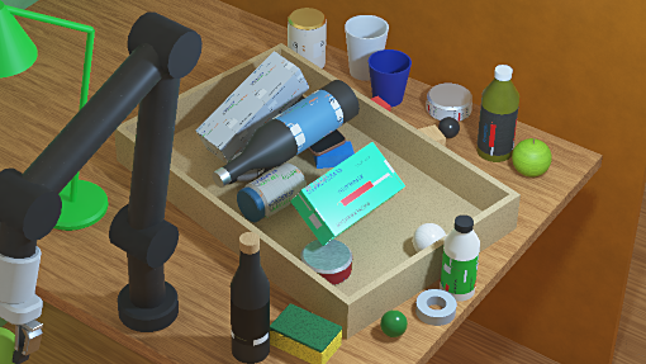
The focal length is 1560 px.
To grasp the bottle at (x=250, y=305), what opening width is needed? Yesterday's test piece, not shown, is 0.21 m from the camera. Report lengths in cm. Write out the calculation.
Depth ≈ 234.1 cm
Edge pixels: (231, 298), (269, 298)
Span in pixels = 269 - 231 = 38 px
Physical span = depth × span in pixels / focal length = 234.1 × 38 / 1560 = 5.7 cm
